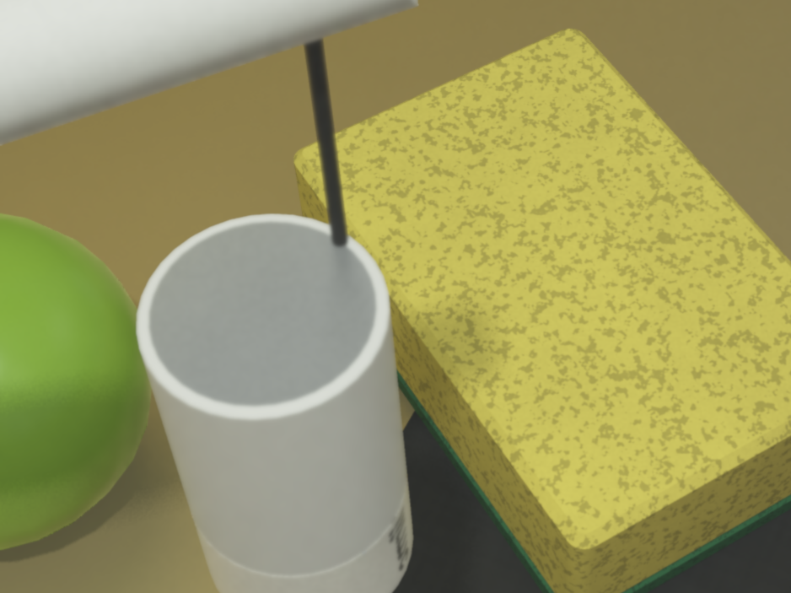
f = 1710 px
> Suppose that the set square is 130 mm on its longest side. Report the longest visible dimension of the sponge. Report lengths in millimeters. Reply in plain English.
I'd say 115 mm.
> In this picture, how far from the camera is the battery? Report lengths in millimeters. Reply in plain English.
I'd estimate 169 mm.
